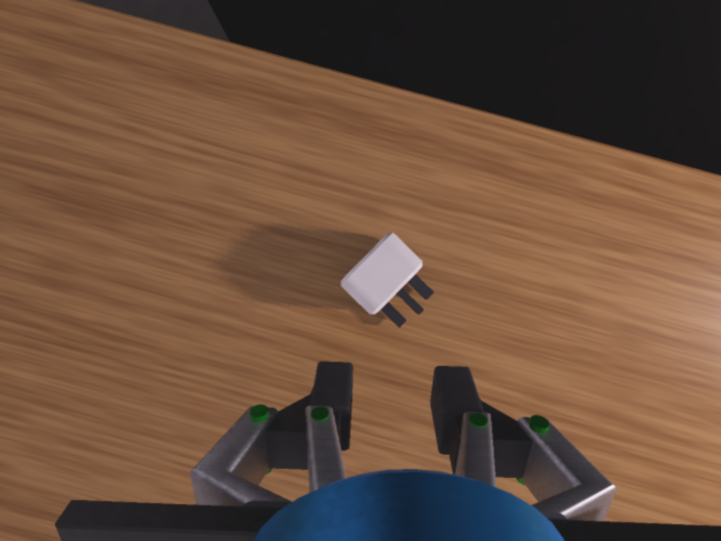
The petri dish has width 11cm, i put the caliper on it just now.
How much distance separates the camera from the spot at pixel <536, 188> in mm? approximately 256 millimetres
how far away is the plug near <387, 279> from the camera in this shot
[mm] approximately 221 millimetres
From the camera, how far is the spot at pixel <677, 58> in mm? approximately 509 millimetres
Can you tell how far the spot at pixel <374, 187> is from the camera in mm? approximately 256 millimetres
